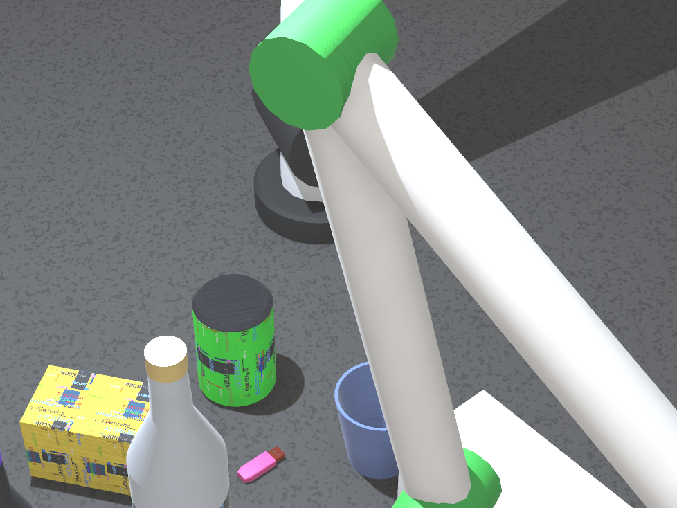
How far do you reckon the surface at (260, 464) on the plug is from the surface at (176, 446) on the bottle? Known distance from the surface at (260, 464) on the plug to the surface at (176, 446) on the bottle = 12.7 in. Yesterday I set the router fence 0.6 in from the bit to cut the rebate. No need to estimate: it's 12.7 in.
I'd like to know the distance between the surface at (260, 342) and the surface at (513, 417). I get 11.1 in.
